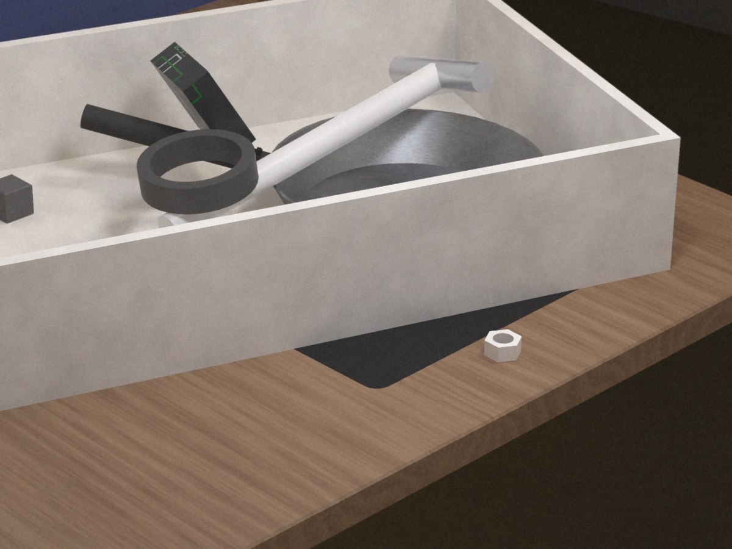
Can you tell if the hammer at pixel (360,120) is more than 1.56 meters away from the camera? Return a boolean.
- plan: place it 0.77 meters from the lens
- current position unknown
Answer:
True
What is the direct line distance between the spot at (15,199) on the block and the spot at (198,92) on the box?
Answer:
0.18 meters
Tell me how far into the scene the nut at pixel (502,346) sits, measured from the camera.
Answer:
1.83 meters
